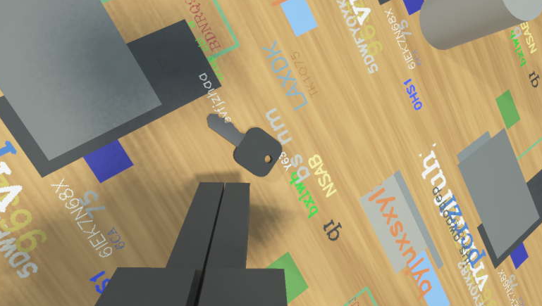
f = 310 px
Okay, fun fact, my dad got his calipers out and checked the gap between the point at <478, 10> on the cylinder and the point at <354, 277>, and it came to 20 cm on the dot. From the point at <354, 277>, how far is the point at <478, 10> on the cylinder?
20 cm

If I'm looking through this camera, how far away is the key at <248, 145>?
about 19.2 cm

